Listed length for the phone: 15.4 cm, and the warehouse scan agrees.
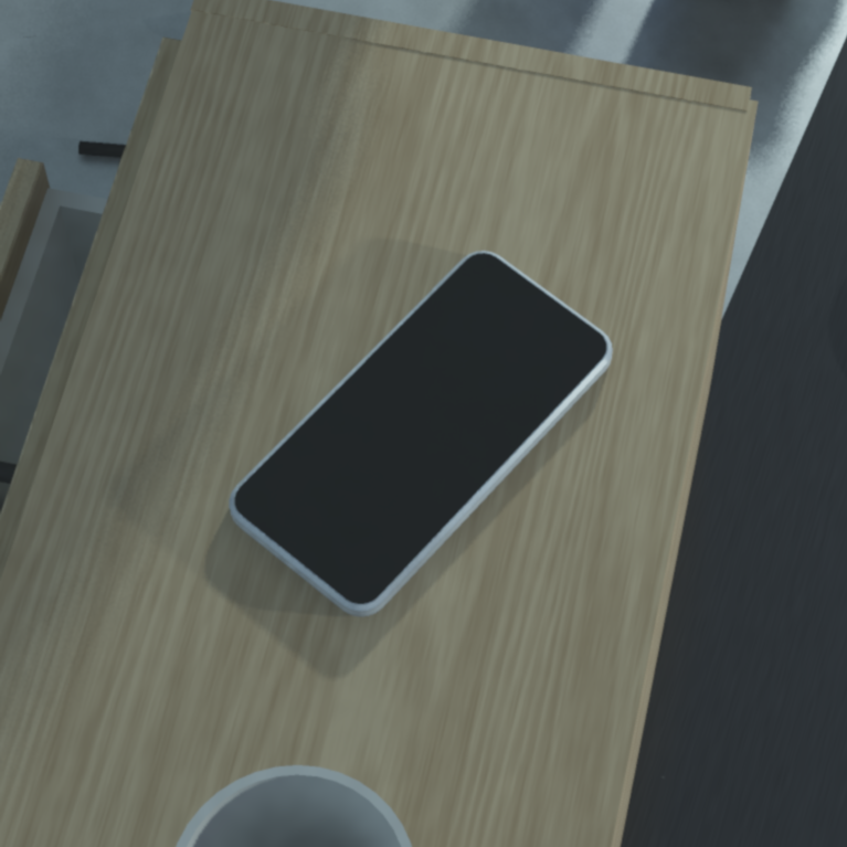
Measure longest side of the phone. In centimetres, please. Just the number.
15.4
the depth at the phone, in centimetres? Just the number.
101.6
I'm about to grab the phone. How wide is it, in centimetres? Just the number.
7.5
